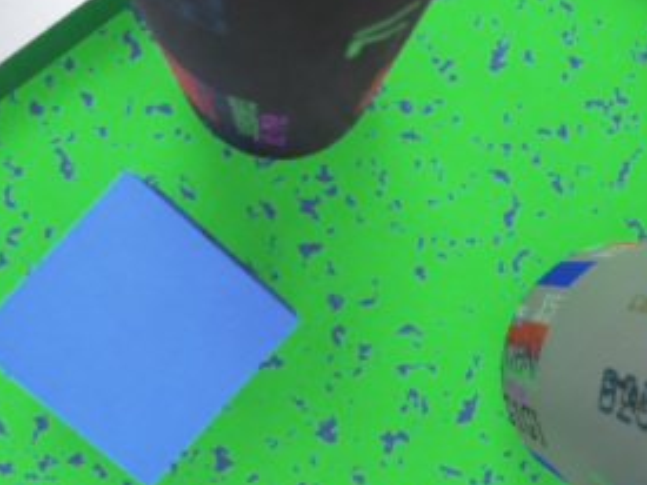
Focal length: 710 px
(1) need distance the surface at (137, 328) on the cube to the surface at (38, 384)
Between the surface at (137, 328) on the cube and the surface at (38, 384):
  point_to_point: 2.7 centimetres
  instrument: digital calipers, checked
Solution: 2.7 centimetres
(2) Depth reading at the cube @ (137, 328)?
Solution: 17.7 centimetres
